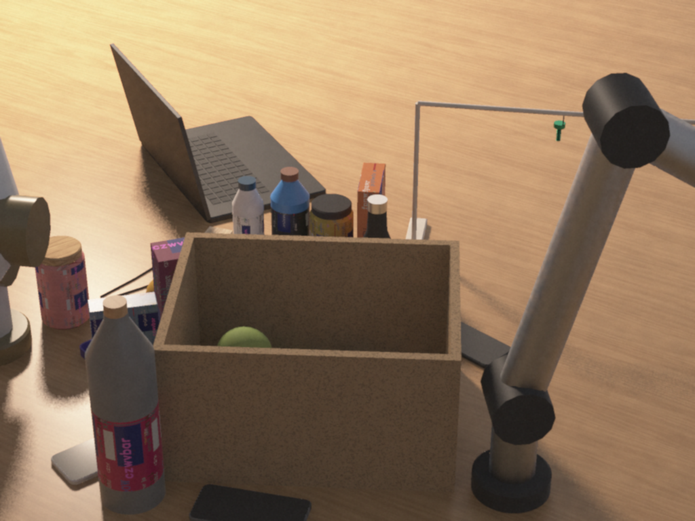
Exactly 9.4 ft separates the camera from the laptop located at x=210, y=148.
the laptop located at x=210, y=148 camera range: 9.4 ft
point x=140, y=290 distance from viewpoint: 8.1 ft
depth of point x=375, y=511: 6.5 ft
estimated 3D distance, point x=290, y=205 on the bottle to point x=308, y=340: 1 ft
